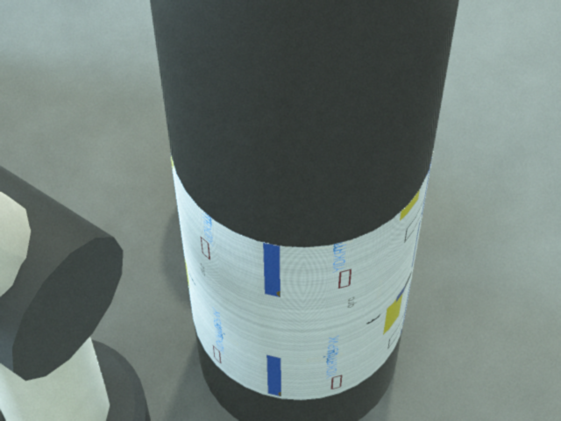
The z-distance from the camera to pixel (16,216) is 35.5 cm.
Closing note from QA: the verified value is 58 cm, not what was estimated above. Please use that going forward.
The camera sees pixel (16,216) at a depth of 58 cm.
